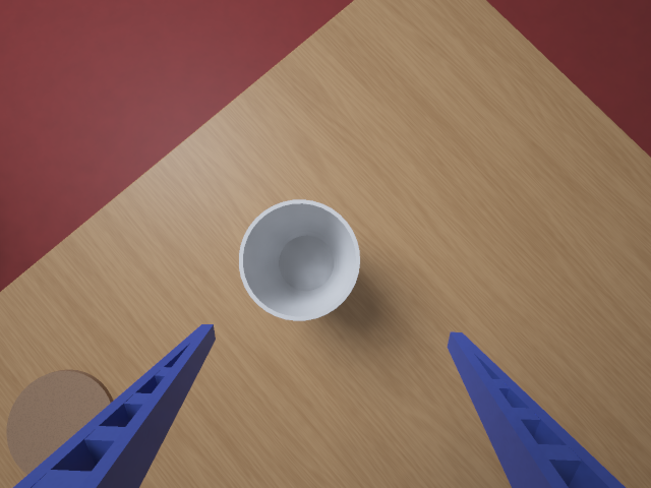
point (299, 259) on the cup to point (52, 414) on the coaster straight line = 280 millimetres
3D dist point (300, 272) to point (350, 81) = 217 millimetres
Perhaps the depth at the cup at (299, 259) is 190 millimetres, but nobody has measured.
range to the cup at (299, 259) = 292 millimetres
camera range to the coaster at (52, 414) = 276 millimetres
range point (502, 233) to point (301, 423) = 282 millimetres
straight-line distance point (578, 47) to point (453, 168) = 1208 millimetres
